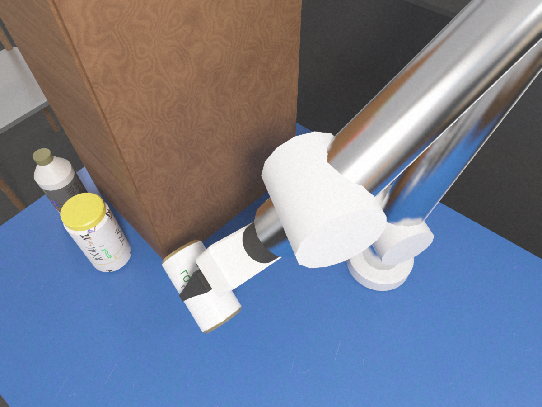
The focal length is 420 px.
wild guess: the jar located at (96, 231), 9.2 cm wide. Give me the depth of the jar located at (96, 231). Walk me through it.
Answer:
Real size ≈ 7.0 cm
Opposite edges: (78, 245), (114, 218)
Size in pixels = sqrt((114 - 78)^2 + (245 - 218)^2) = 45 px
Distance from the camera = focal length * real size / size in pixels = 420 * 7.0 / 45 = 65.3 cm
